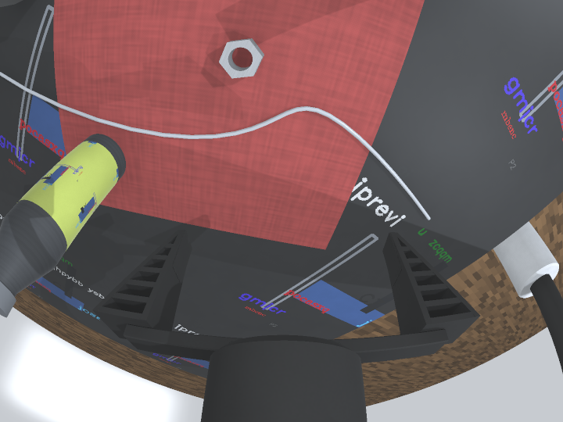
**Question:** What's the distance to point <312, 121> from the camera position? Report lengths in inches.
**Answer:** The distance between the lens and point <312, 121> is 8 in.

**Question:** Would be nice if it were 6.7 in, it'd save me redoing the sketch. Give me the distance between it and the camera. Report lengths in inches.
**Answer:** The camera depth at point <312, 121> is 8 in.

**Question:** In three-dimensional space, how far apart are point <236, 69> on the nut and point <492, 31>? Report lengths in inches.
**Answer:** The Euclidean distance from point <236, 69> on the nut to point <492, 31> measures 7.9 in.

